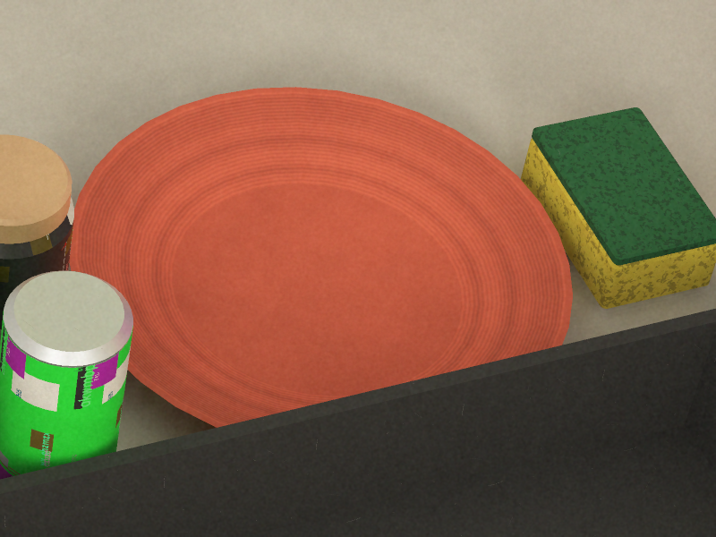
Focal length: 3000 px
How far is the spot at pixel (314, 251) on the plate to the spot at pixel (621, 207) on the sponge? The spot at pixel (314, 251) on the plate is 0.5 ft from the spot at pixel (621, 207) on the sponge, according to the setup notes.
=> 0.5 ft
